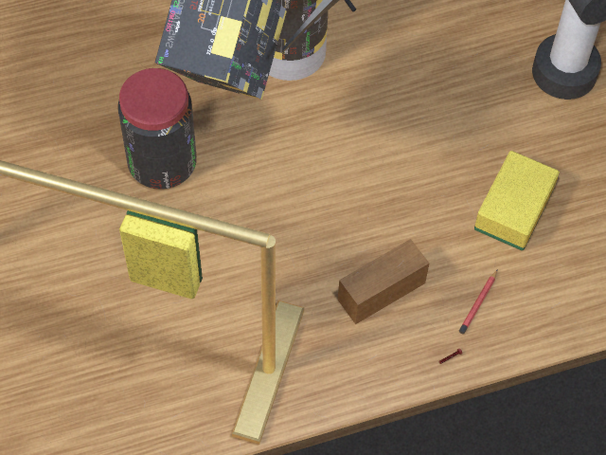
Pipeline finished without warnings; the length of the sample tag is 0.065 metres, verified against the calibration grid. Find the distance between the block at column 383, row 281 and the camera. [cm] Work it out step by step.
Real size ~ 10.2 cm
Endpoints: (342, 305), (423, 257)
Size in the image = sqrt((423 - 342)**2 + (305 - 257)**2) = 94 px
Focal length ~ 1410 px
Distance = focal length * real size / size in the image = 1410 * 10.2 / 94 = 153.0 cm
